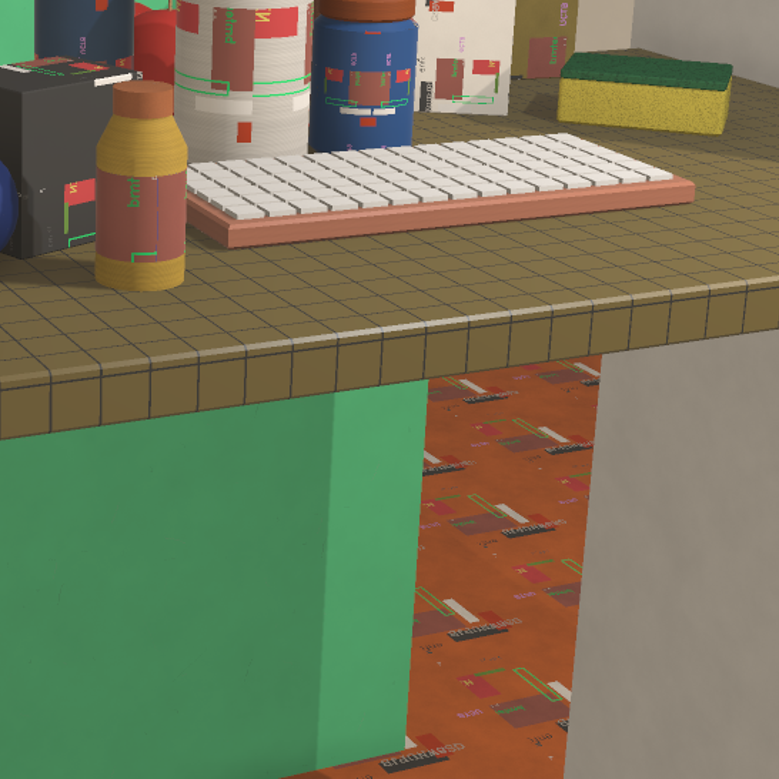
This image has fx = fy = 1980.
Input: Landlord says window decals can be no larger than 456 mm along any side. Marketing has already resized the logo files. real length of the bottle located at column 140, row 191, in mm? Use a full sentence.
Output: The longest visible dimension of the bottle located at column 140, row 191 is 104 millimeters.
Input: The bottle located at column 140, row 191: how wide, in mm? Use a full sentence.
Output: The true width of the bottle located at column 140, row 191 is 44 millimeters.
